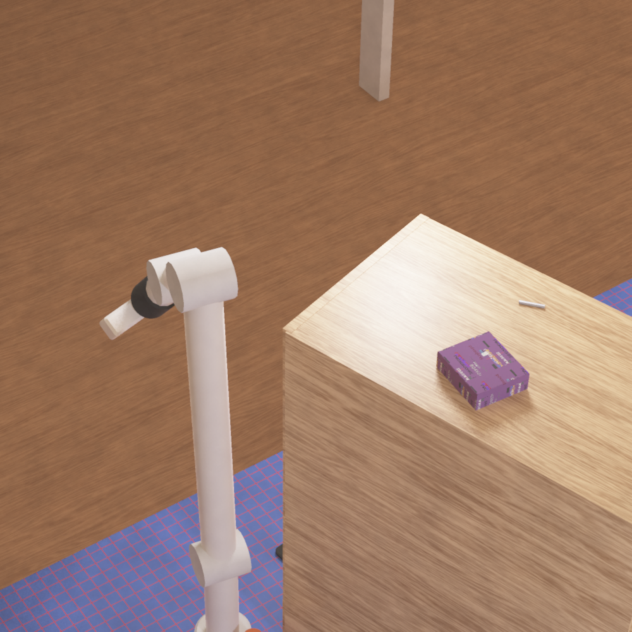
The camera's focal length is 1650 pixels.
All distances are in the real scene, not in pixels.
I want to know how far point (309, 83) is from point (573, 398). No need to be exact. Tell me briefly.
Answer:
Somewhere around 3 metres.
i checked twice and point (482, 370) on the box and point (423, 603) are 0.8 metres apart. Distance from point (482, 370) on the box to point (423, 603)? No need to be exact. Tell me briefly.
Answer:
I get 0.8 metres.
